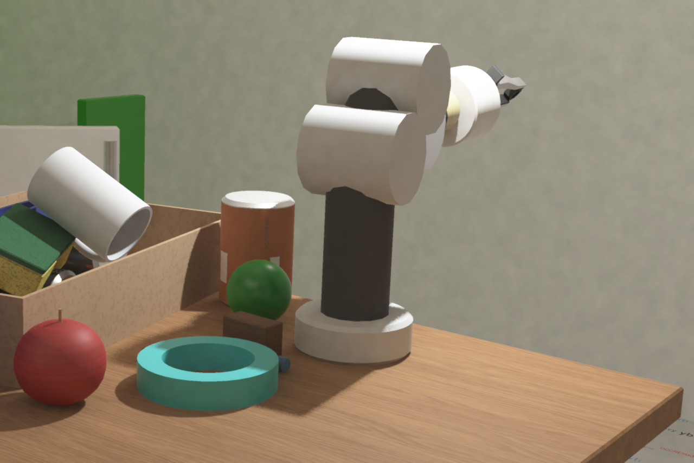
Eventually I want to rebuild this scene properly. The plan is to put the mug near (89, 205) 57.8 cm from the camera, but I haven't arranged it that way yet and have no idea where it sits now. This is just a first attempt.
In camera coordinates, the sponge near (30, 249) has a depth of 108.5 cm.
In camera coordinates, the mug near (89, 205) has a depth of 111 cm.
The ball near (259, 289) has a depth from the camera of 113 cm.
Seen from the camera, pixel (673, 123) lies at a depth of 331.7 cm.
